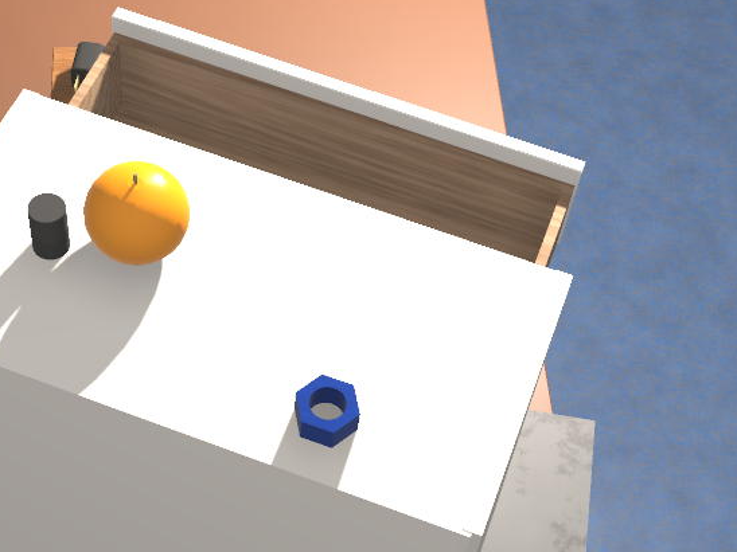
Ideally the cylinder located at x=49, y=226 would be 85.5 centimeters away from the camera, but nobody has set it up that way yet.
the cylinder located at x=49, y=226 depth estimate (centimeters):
107.2
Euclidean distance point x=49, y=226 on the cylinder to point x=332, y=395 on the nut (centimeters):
22.2
